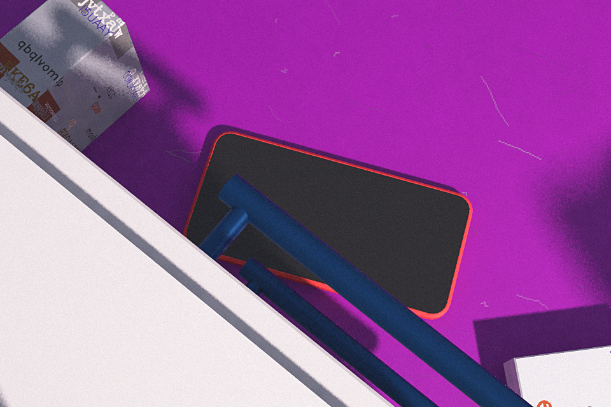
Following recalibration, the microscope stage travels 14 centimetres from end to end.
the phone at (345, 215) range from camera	52 centimetres
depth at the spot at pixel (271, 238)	32 centimetres
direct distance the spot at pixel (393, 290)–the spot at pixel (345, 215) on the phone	5 centimetres
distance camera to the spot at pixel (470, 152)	54 centimetres
